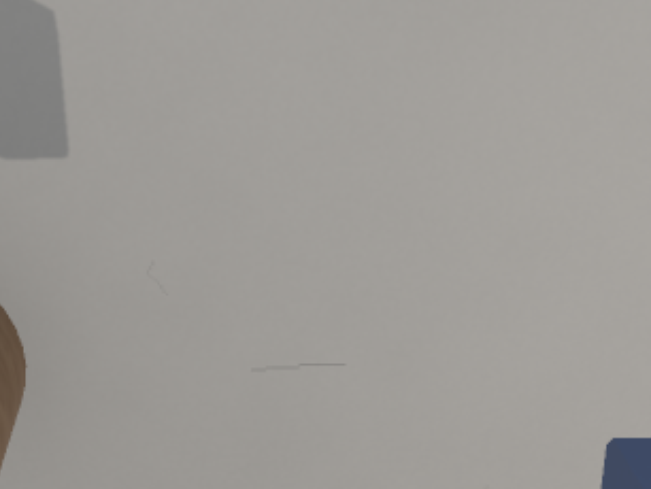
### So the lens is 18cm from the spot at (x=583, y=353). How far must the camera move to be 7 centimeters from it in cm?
11 centimeters

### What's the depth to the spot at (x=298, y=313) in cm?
About 17.2 centimeters

